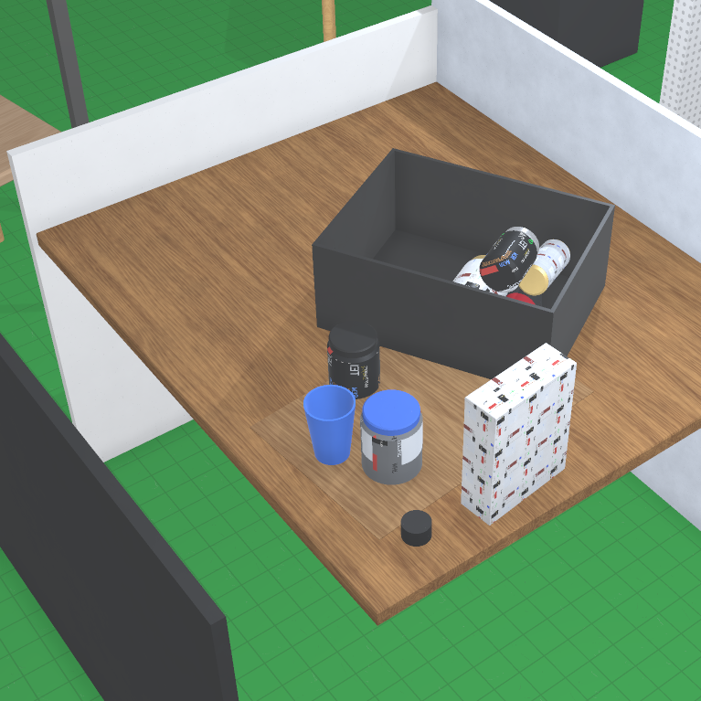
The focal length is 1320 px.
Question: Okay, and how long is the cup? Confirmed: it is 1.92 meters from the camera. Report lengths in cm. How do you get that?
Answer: Distance from the camera ≈ 192.0 cm (given)
Edge pixels: (329, 385), (329, 464)
Size in pixels = 464 - 385 = 79 px
Physical size = distance from the camera × size in pixels / focal length = 192.0 × 79 / 1320 = 11.5 cm
